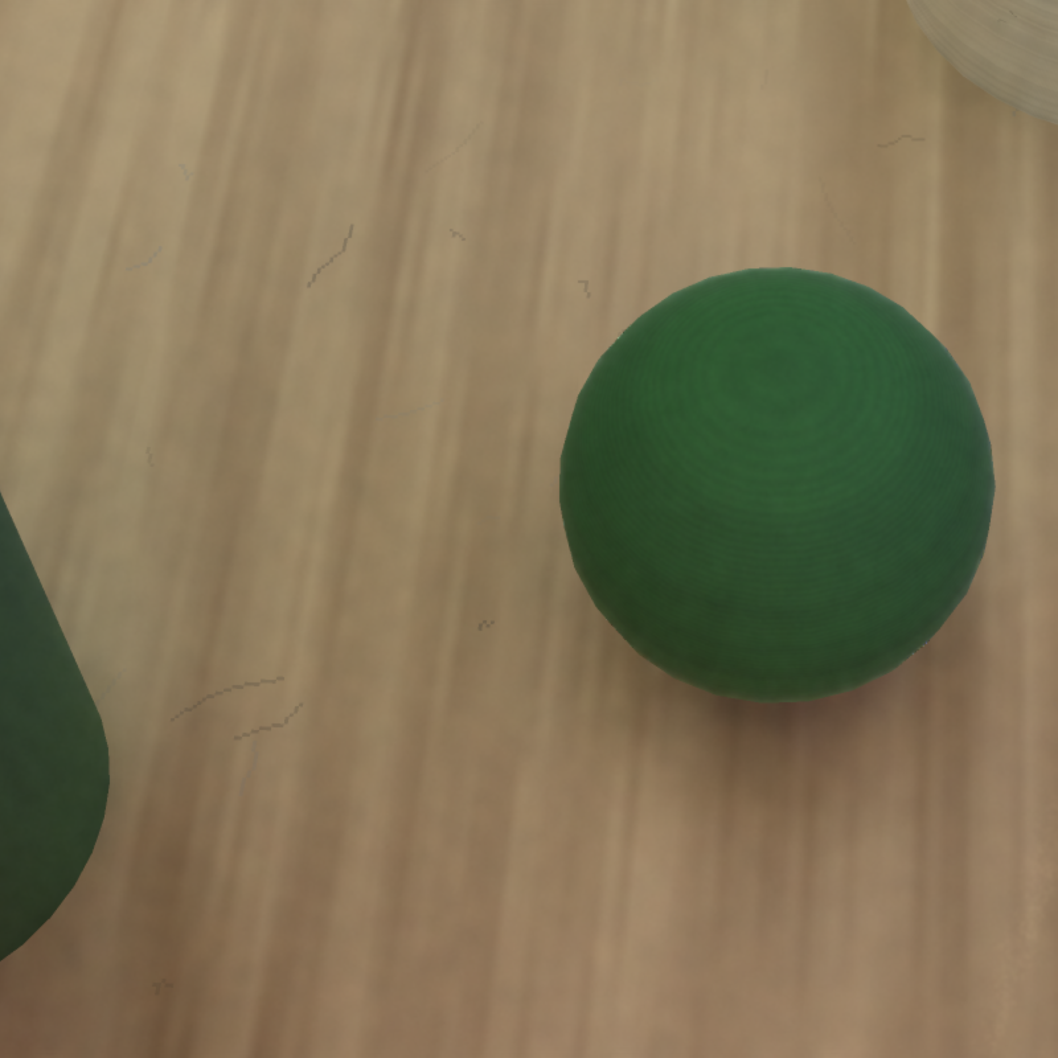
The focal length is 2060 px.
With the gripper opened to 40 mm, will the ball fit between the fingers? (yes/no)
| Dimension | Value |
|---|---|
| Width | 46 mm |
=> No
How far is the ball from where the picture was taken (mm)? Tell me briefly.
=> It's 205 mm away.
